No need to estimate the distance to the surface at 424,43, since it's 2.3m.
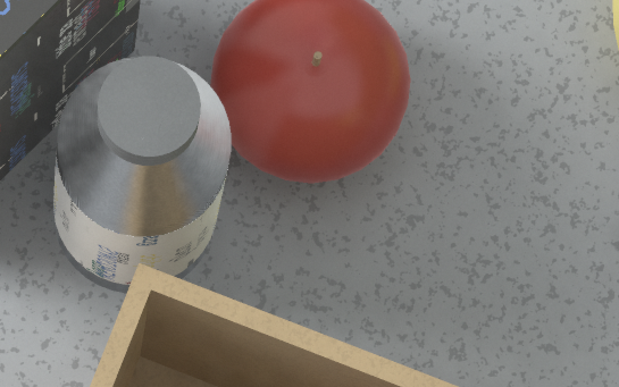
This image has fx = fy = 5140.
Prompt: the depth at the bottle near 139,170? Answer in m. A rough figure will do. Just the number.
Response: 2.1

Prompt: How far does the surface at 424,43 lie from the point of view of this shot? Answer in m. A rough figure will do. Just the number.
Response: 2.3

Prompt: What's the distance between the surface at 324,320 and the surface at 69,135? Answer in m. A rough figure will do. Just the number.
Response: 0.2

